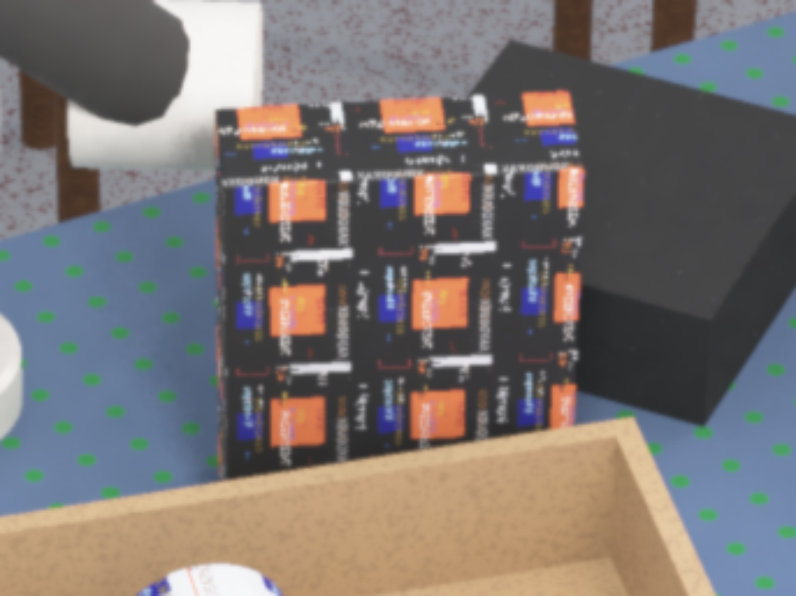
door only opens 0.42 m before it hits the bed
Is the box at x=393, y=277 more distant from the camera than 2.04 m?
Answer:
Yes.
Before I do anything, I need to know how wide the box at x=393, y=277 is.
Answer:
~0.16 m.
